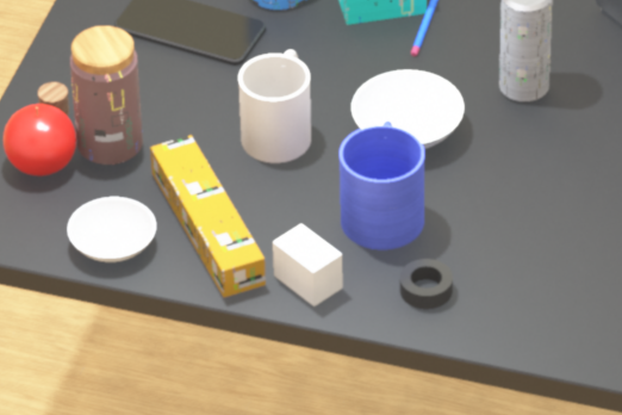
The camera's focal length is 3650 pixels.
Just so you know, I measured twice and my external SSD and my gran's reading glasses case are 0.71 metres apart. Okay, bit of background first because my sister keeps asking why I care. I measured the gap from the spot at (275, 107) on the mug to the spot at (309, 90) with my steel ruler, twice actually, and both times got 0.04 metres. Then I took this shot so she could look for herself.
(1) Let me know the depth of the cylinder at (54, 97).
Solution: The range from the camera to the cylinder at (54, 97) is 3.35 metres.
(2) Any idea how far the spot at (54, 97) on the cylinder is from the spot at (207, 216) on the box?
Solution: The spot at (54, 97) on the cylinder and the spot at (207, 216) on the box are 0.22 metres apart.
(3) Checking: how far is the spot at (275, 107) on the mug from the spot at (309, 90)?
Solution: The vector from the spot at (275, 107) on the mug to the spot at (309, 90) has a length of 0.04 metres.
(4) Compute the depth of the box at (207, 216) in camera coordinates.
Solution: The distance from the camera to the box at (207, 216) is 3.22 metres.
